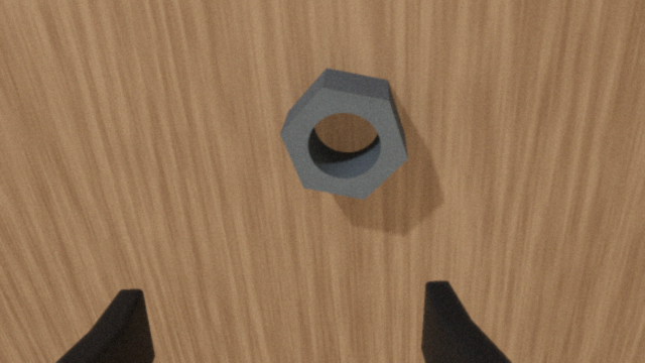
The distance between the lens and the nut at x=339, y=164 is 0.198 m.
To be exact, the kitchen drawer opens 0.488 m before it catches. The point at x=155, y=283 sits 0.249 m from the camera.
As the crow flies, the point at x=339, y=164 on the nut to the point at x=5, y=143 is 0.136 m.
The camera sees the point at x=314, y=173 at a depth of 0.19 m.
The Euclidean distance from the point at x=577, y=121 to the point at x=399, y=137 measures 0.068 m.
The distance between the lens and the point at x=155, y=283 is 0.249 m.
